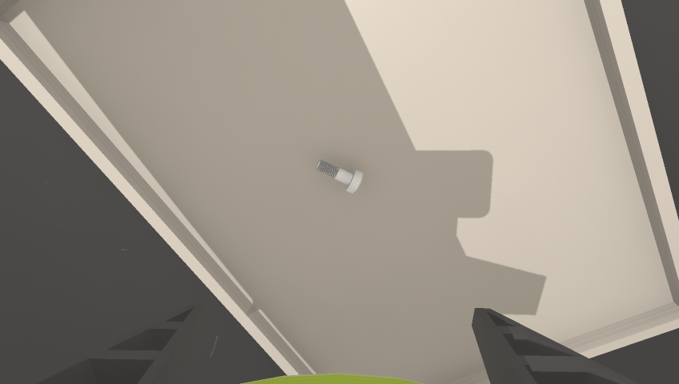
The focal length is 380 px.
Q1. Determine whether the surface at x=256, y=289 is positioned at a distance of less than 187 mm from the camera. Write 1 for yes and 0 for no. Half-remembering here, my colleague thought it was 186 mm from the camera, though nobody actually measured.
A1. 0.

